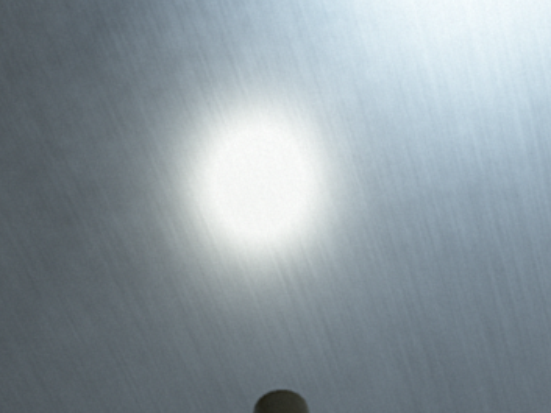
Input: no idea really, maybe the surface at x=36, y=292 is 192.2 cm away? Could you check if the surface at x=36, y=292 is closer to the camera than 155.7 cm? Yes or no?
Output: yes
